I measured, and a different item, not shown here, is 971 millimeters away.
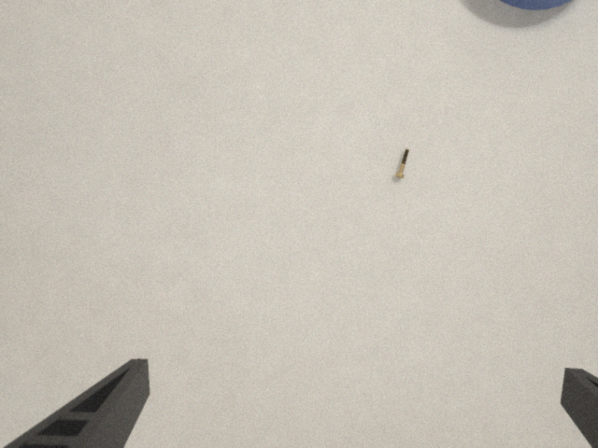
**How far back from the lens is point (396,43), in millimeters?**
348

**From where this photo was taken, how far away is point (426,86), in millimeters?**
348

